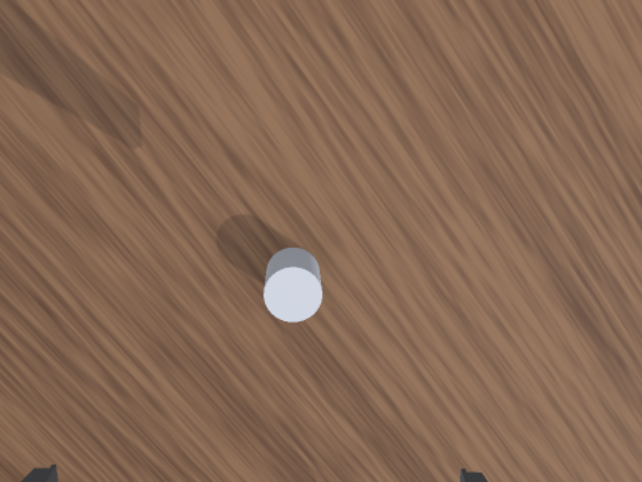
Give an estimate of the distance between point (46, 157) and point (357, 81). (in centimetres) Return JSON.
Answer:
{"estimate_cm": 10}
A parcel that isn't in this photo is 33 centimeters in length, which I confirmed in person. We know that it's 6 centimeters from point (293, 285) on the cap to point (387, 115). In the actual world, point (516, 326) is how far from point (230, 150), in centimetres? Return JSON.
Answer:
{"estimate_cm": 11}
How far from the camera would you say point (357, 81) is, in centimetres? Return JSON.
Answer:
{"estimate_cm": 19}
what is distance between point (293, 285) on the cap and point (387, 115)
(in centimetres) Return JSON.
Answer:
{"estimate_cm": 6}
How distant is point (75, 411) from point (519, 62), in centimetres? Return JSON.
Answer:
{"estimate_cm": 19}
